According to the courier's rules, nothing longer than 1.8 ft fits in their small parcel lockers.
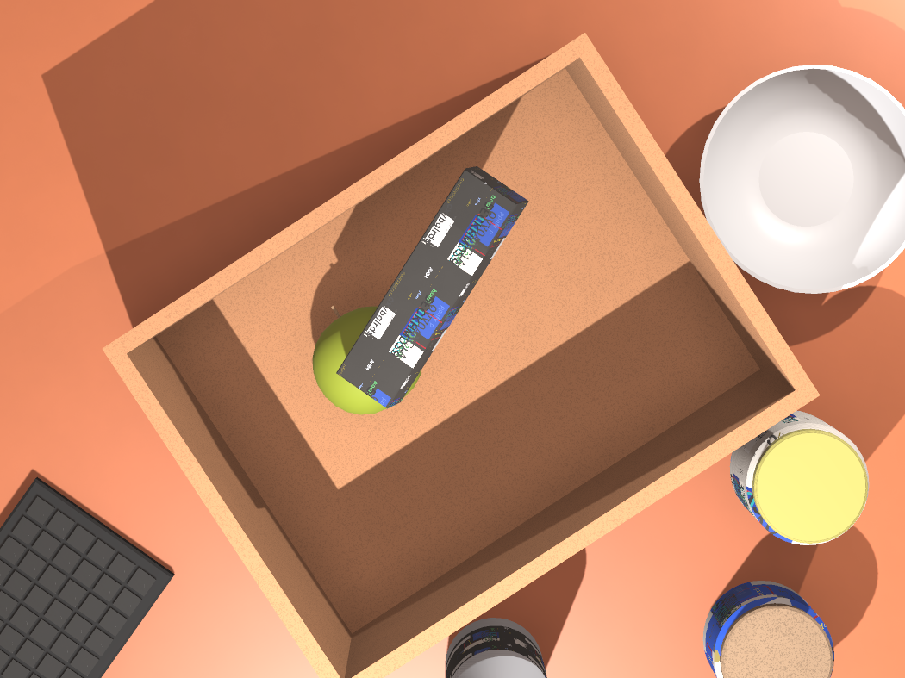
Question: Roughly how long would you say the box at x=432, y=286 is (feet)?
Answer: 0.6 ft

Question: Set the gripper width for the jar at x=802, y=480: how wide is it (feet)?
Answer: 0.3 ft

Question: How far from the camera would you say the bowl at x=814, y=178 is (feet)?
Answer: 7.3 ft

